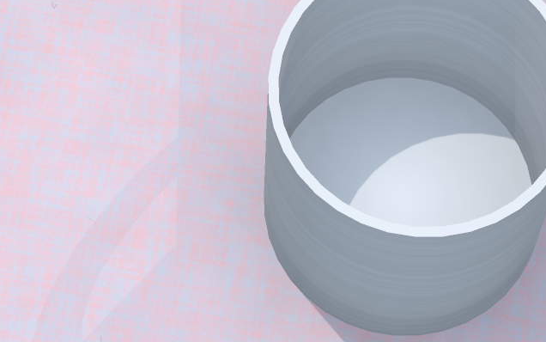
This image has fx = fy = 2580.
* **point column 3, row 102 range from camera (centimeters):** 84.5
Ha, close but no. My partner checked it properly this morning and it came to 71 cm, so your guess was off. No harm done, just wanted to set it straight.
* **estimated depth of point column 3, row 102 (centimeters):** 71
